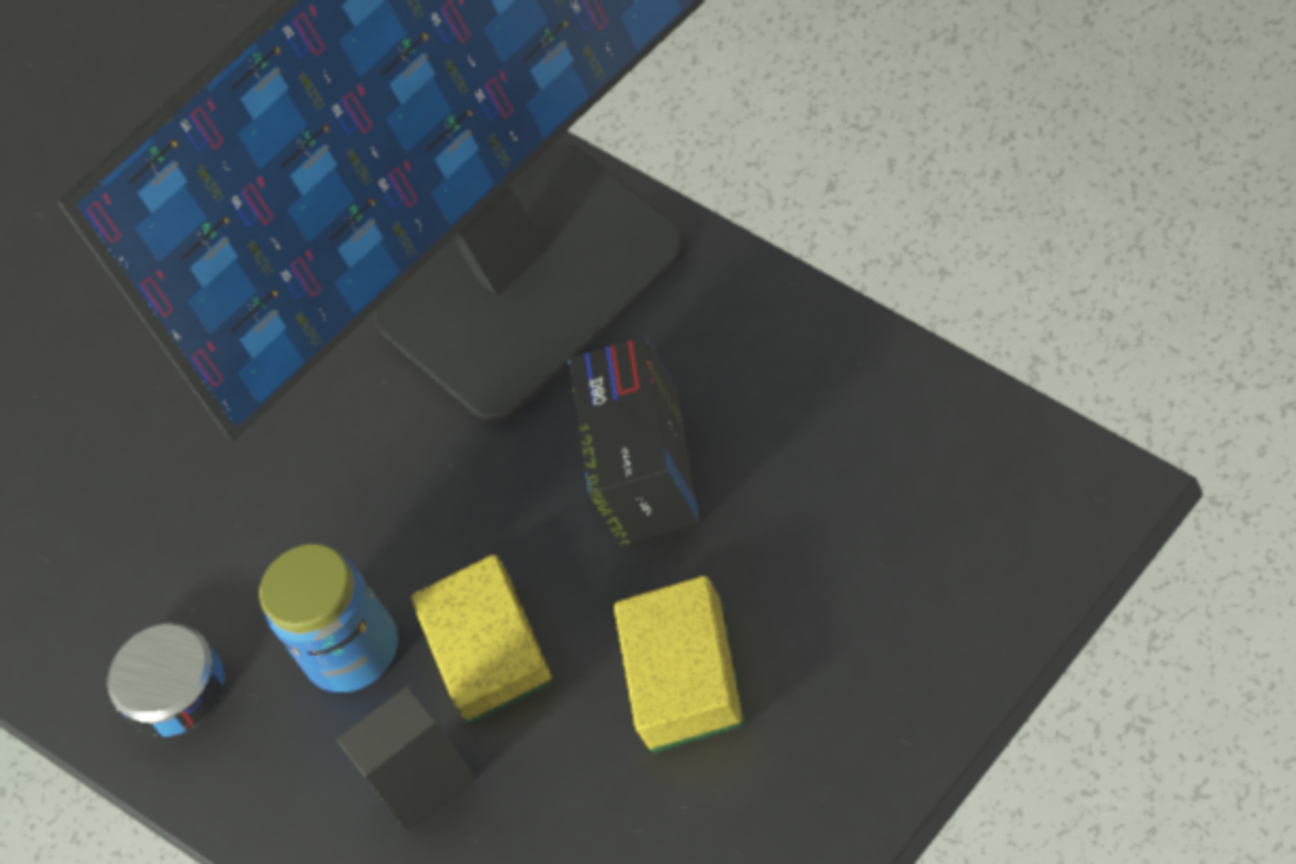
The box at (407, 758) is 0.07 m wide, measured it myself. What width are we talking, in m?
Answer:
It's 0.07 m.
